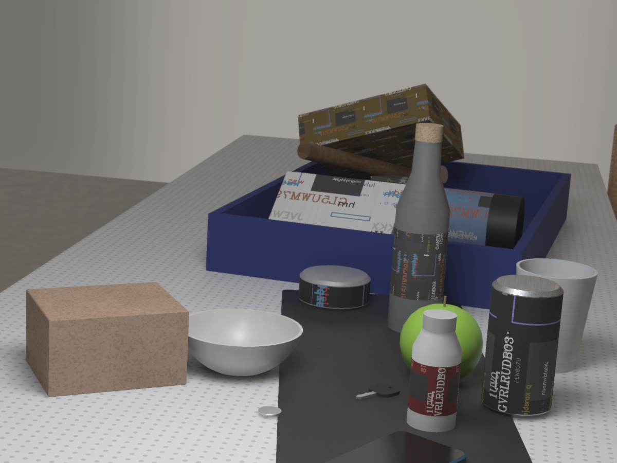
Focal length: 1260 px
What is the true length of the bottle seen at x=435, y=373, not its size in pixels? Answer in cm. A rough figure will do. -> 11 cm
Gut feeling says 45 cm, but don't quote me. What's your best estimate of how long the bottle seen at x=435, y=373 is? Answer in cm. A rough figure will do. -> 11 cm
